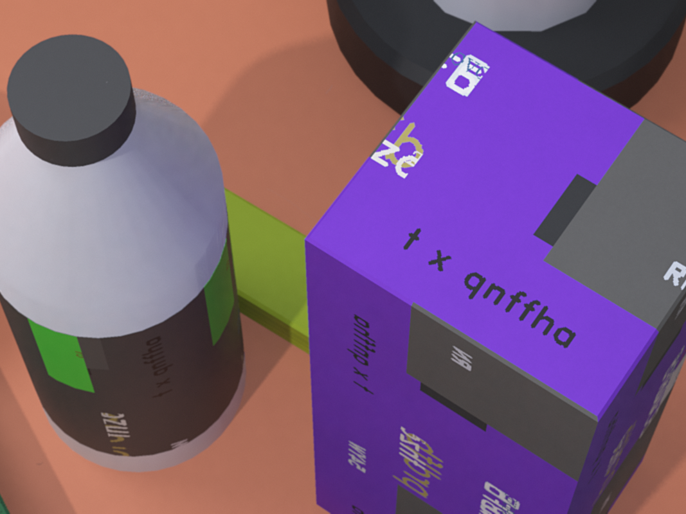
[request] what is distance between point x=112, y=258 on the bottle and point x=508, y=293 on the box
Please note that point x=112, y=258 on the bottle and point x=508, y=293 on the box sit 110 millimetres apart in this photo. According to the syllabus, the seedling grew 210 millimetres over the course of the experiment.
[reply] A string stretched from point x=112, y=258 on the bottle to point x=508, y=293 on the box would measure 110 millimetres.
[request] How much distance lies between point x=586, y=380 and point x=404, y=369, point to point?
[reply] Measured point to point, point x=586, y=380 and point x=404, y=369 are 56 millimetres apart.
